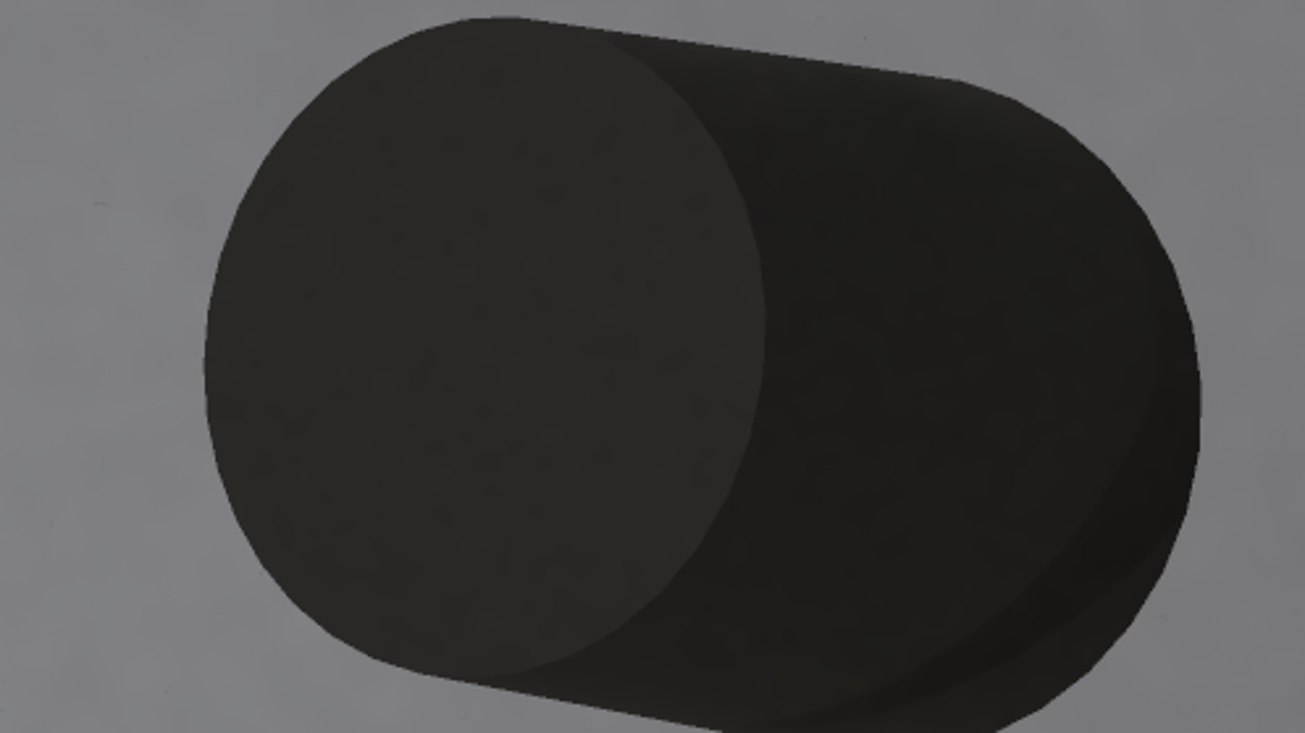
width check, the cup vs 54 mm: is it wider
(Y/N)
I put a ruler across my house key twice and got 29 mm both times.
Y
